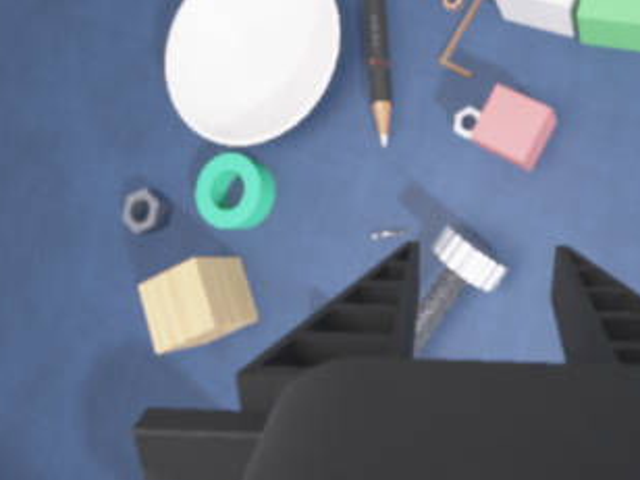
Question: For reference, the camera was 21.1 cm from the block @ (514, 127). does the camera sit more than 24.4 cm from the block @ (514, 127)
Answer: No

